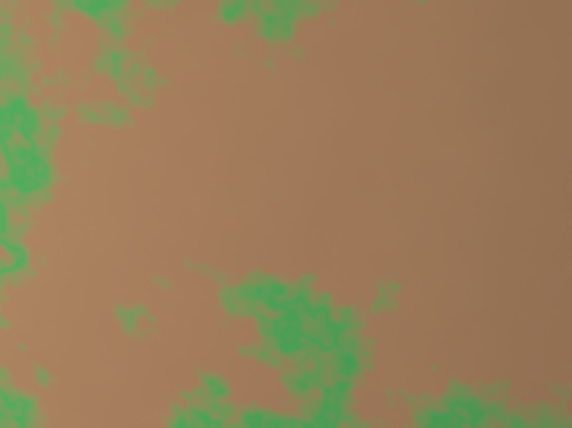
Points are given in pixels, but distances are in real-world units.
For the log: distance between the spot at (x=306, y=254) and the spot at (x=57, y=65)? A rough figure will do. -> approximately 7 cm
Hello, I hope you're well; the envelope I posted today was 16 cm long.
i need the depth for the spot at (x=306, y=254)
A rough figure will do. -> approximately 26 cm
